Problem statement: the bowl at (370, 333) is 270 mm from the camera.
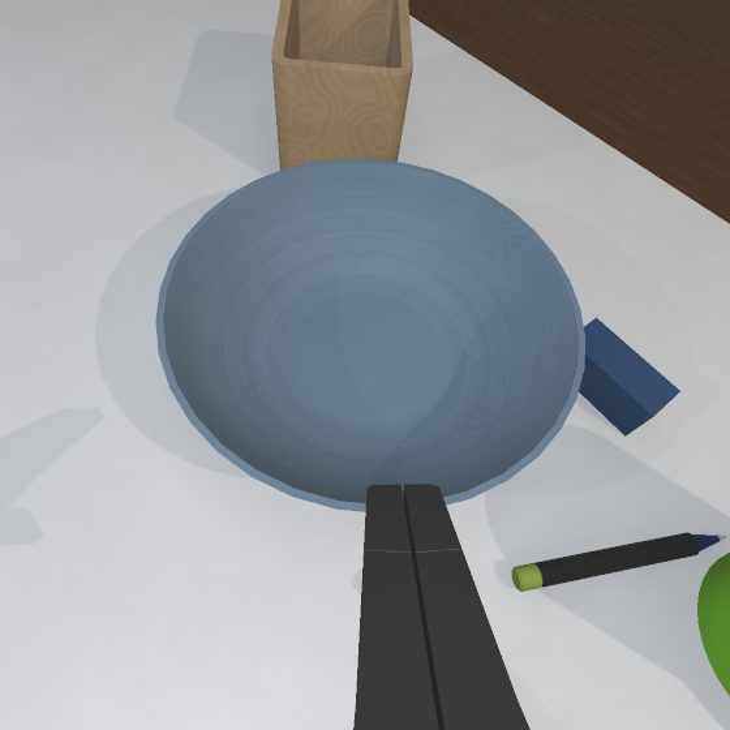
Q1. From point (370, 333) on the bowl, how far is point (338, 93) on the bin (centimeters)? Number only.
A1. 12.8

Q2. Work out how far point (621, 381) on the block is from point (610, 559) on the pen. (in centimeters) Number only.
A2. 8.3

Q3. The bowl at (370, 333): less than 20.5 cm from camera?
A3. no

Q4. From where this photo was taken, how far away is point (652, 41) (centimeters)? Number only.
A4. 177.7

